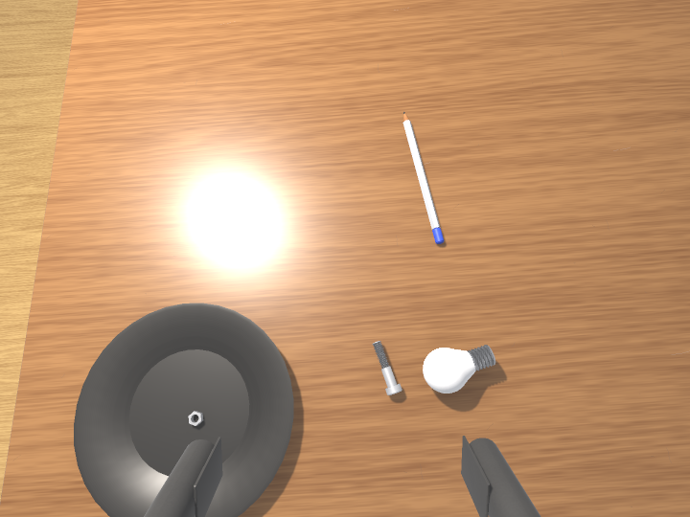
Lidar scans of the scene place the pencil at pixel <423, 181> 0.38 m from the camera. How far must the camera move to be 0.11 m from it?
That would be 0.27 m.
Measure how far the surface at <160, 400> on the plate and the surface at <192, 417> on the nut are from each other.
It comes to 0.031 m.
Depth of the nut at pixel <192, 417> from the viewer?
It's 0.328 m away.
